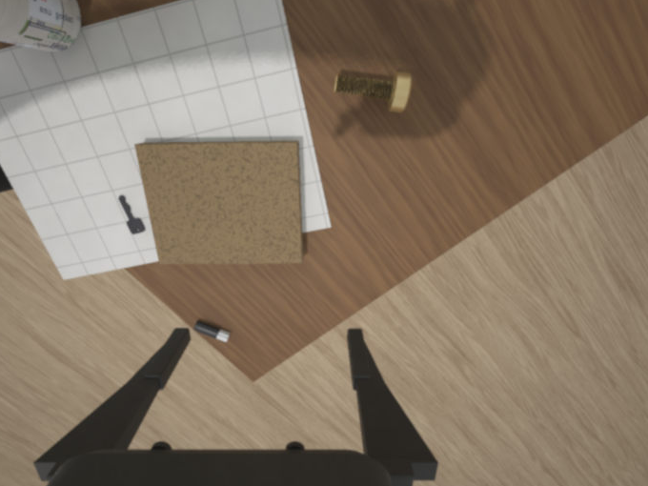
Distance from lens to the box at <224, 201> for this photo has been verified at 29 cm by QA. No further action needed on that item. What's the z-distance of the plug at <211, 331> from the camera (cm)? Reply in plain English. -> Seen from the camera, the plug at <211, 331> lies at a depth of 35 cm.
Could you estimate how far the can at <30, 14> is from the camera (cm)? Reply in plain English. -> The can at <30, 14> sits 21.2 cm from the camera.
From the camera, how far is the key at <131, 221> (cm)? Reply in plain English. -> The camera sees the key at <131, 221> at a depth of 31.2 cm.
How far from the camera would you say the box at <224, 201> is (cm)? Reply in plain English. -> The box at <224, 201> sits 29 cm from the camera.
